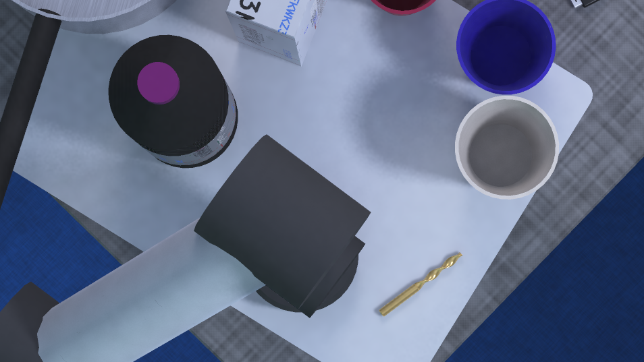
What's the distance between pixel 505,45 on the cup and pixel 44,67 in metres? about 0.4 m
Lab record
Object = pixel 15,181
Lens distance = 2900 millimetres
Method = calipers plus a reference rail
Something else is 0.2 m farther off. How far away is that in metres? 3.1 m
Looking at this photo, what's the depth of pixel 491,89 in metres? about 2.12 m
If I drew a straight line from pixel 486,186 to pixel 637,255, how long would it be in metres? about 0.76 m
